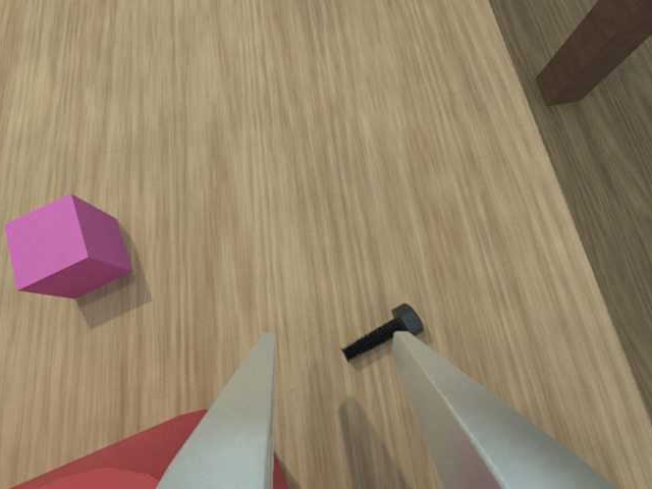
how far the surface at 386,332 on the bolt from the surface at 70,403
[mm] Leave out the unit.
161
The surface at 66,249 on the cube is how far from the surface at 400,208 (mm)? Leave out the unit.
165
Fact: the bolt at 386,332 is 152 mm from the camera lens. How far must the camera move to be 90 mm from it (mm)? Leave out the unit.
62
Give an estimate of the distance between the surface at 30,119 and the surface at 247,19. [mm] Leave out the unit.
161
